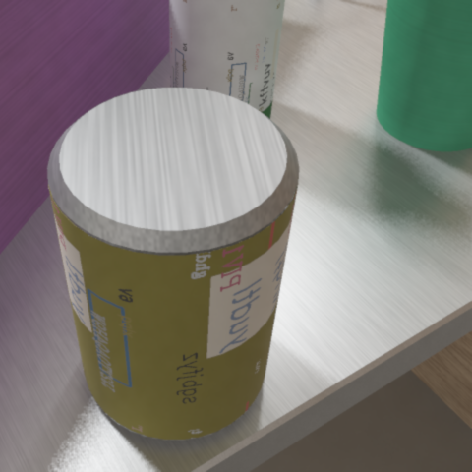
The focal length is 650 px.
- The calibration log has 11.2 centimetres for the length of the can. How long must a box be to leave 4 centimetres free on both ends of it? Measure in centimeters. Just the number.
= 19.2
